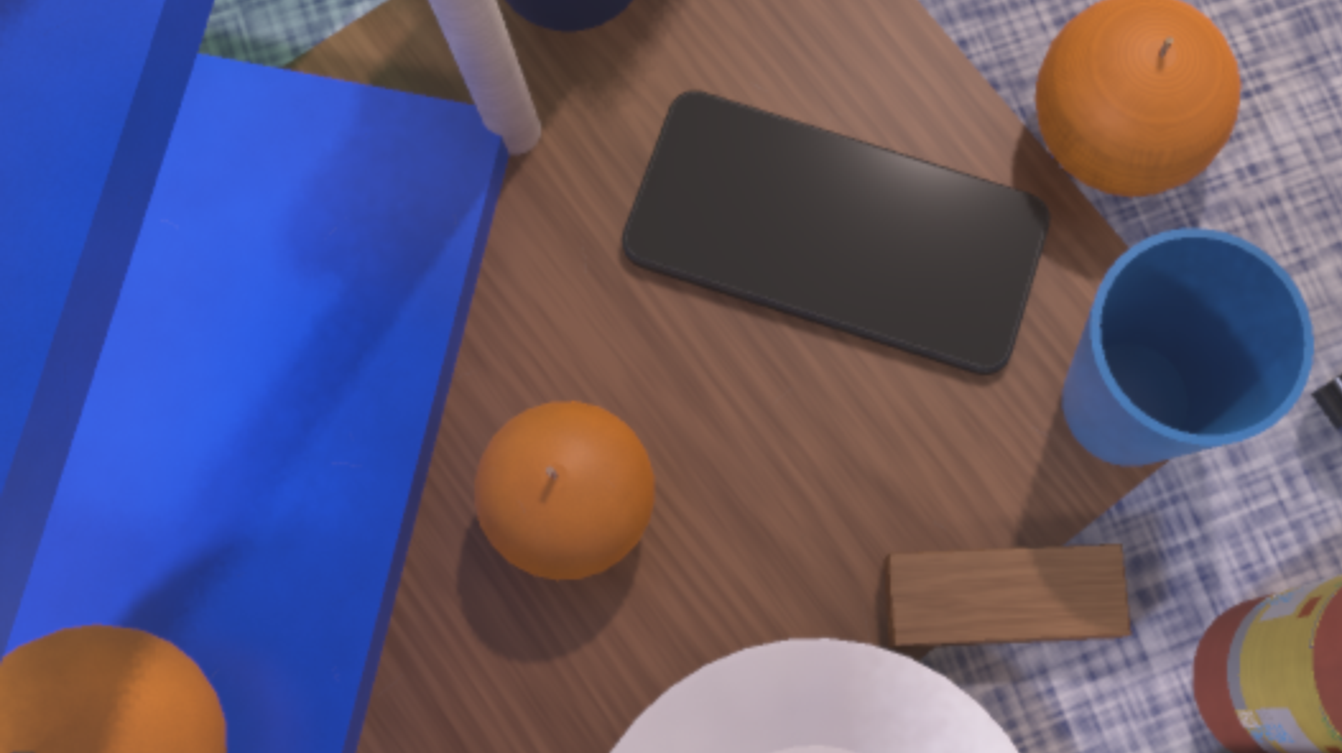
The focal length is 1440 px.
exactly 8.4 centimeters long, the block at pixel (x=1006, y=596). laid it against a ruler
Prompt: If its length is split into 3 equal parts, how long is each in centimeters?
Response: 2.8 centimeters.

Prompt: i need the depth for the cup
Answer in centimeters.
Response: 52.5 centimeters.

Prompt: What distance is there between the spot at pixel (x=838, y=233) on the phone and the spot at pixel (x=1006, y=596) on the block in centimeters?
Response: 14.9 centimeters.

